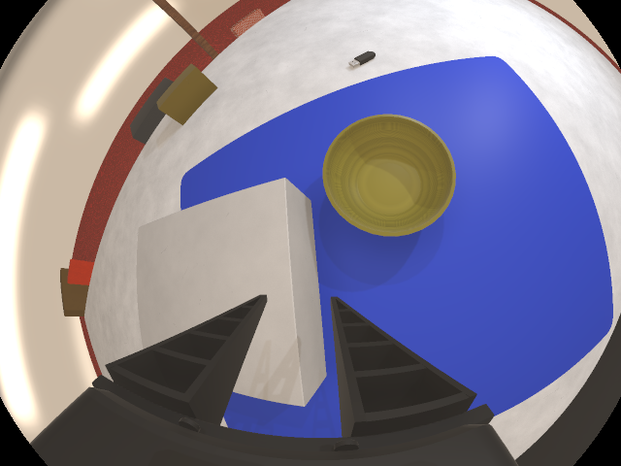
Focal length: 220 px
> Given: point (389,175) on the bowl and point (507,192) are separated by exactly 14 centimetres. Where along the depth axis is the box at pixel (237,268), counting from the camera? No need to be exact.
18 centimetres
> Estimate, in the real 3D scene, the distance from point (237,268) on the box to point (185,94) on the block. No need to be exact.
39 centimetres
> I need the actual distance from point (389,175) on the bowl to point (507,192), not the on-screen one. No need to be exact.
14 centimetres
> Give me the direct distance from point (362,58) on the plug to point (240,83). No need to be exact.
23 centimetres
